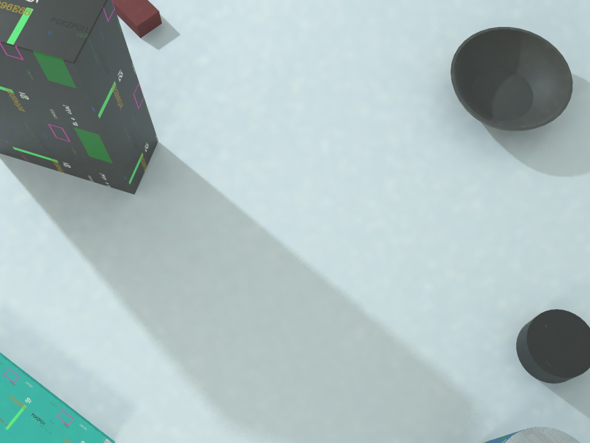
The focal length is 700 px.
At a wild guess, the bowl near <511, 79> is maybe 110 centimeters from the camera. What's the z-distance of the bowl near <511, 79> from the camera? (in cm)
70.9 centimeters
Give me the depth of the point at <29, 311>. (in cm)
61.2 centimeters
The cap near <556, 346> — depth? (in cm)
58.2 centimeters
